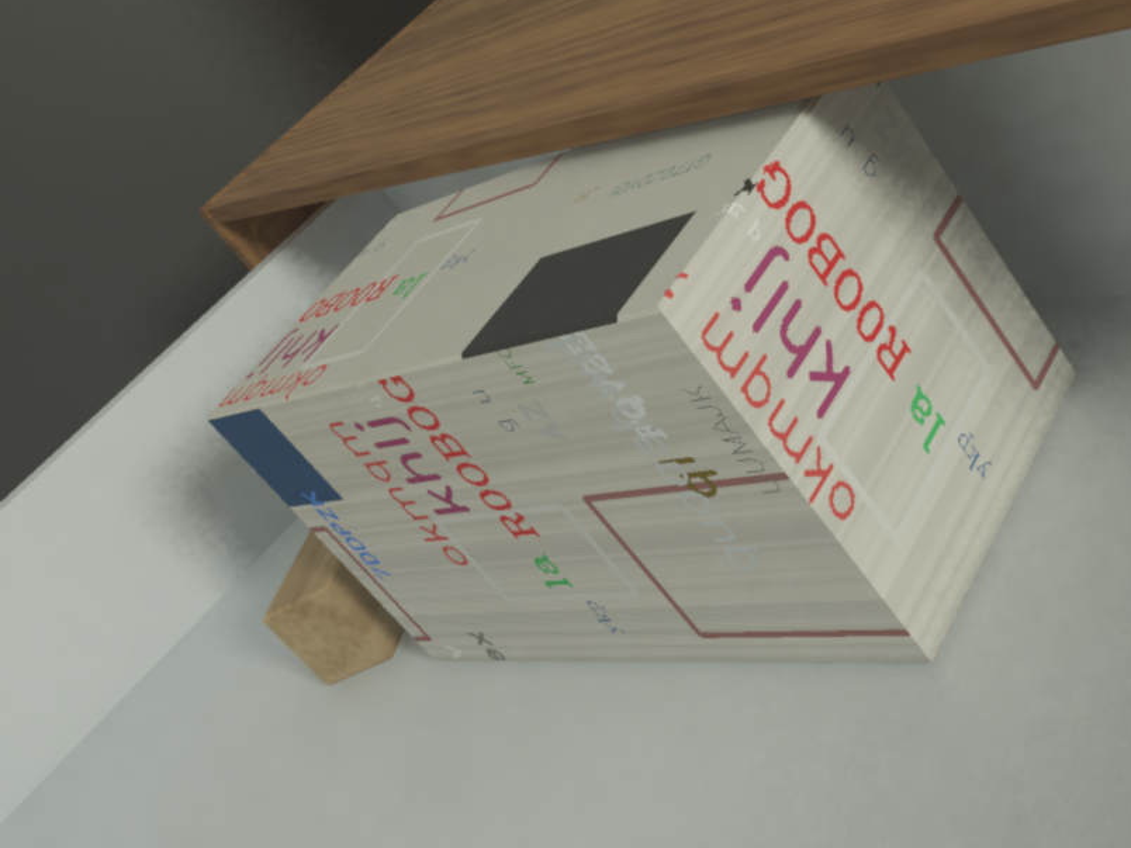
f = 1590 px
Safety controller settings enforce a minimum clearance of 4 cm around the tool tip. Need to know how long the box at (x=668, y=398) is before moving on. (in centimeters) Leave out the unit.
14.8
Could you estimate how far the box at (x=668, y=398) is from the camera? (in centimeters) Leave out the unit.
22
